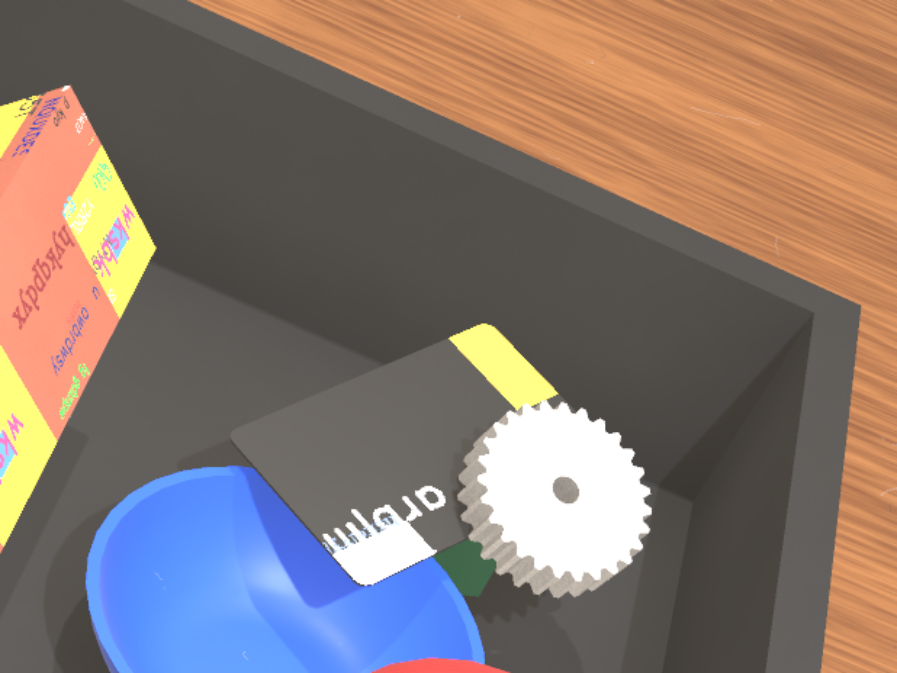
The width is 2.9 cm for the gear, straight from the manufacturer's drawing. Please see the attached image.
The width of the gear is 2.9 cm.
